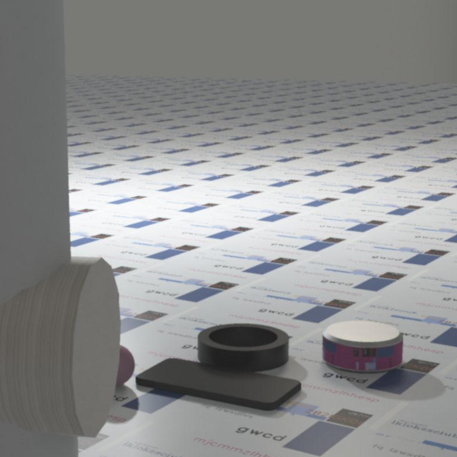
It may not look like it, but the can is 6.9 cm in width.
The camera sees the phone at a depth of 86 cm.
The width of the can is 6.9 cm.
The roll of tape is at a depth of 97.6 cm.
